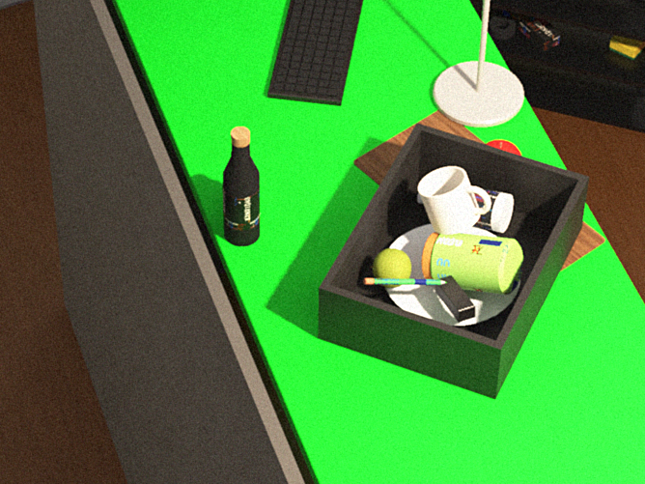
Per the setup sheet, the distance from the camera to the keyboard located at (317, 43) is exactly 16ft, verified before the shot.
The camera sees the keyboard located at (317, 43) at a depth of 16ft.
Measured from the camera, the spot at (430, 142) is 14.9ft away.
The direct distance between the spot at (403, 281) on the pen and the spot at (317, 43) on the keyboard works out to 2.6ft.
